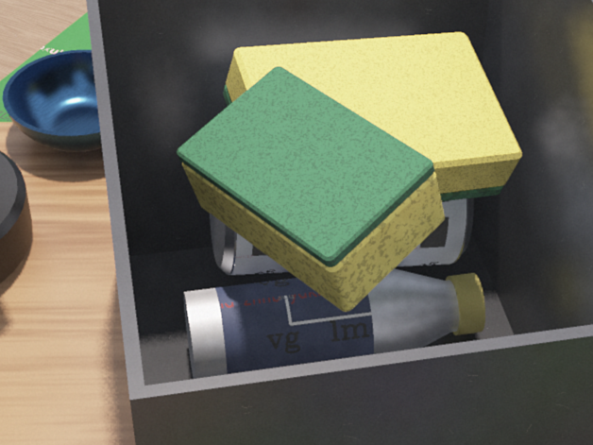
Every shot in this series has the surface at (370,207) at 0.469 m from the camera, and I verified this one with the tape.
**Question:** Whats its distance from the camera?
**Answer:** 0.469 m

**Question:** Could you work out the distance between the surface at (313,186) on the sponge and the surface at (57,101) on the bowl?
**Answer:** 0.385 m

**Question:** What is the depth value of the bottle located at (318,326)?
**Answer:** 0.632 m

